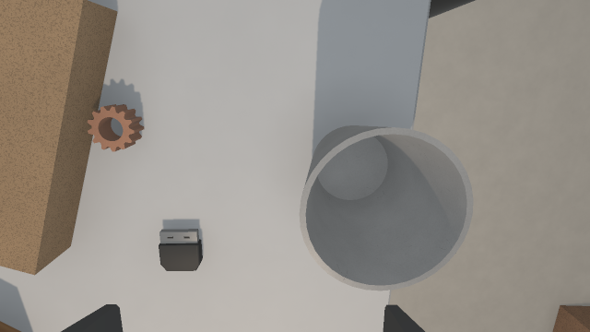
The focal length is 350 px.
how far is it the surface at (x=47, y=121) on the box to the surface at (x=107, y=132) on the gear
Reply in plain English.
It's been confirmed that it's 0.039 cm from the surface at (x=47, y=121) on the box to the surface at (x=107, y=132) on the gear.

Roughly 3.9 cm. The 0.039 cm figure must have the wrong number or unit.

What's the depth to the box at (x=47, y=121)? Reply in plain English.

20 cm.

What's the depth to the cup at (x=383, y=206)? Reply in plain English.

23.5 cm.

